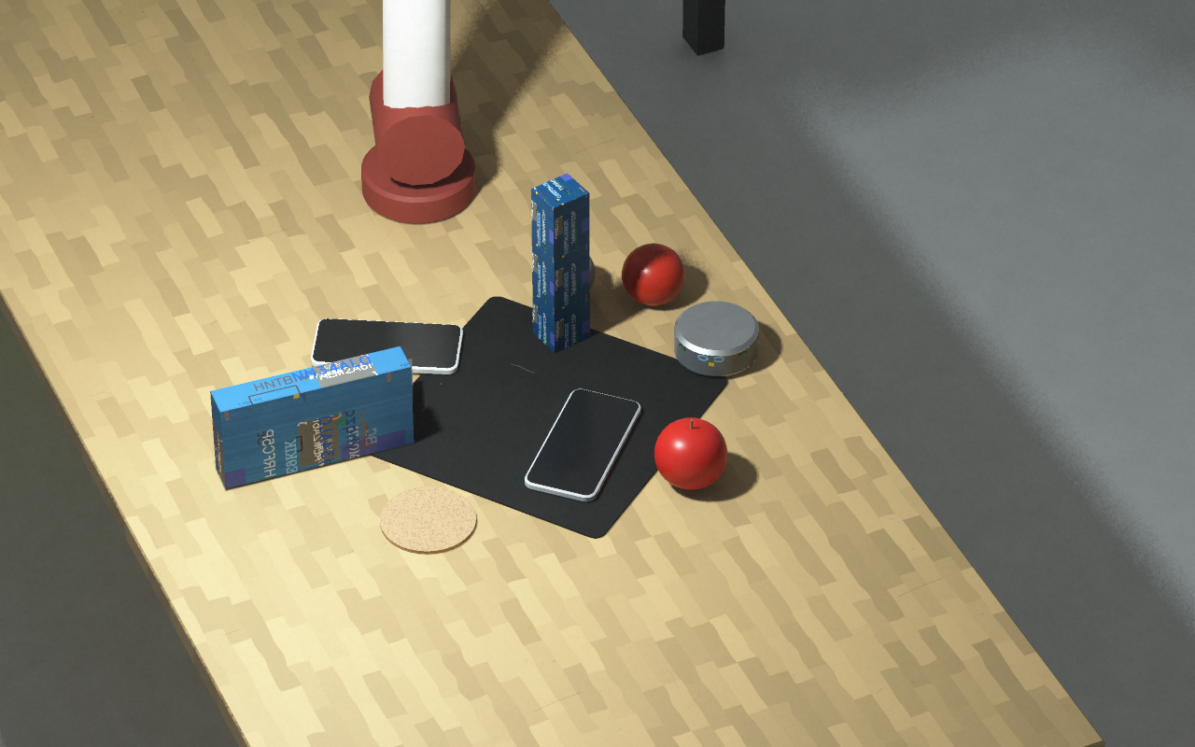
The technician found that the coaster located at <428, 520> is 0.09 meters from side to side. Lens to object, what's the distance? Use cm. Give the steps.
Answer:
Real size ≈ 9.0 cm (as stated)
Edge pixels: (380, 520), (475, 520)
Apparent size = 475 - 380 = 95 px
Focal length ≈ 4500 px
Depth = focal length × real size / apparent size = 4500 × 9.0 / 95 = 426.3 cm
